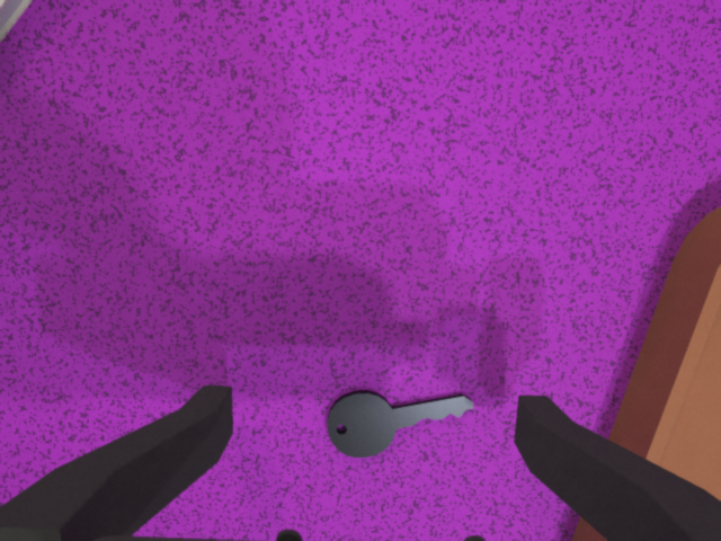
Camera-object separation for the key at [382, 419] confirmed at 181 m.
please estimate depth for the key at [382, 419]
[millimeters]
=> Roughly 181 mm. The 181 m figure must have the wrong number or unit.
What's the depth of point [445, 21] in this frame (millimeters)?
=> Approximately 162 mm.
